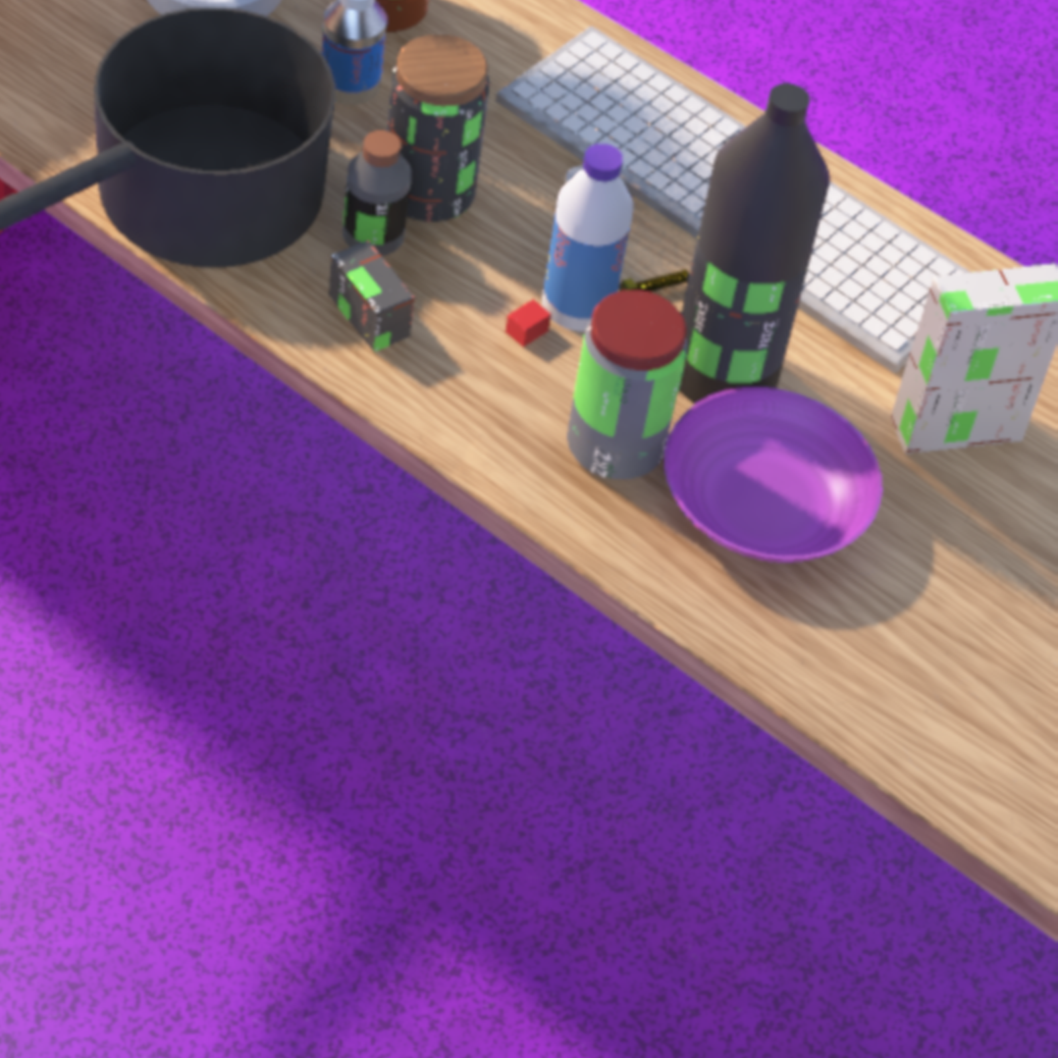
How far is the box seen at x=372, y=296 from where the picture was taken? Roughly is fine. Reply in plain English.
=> Looks like 2.2 m.
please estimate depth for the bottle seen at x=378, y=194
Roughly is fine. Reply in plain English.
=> The camera is 2.3 m from the bottle seen at x=378, y=194.
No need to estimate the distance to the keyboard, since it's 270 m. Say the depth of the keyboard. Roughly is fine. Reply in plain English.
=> About 2.4 m, going by the photo. Is 270 m a typo?
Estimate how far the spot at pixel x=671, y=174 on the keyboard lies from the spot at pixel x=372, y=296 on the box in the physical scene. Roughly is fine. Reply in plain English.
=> They're about 0.3 m apart.
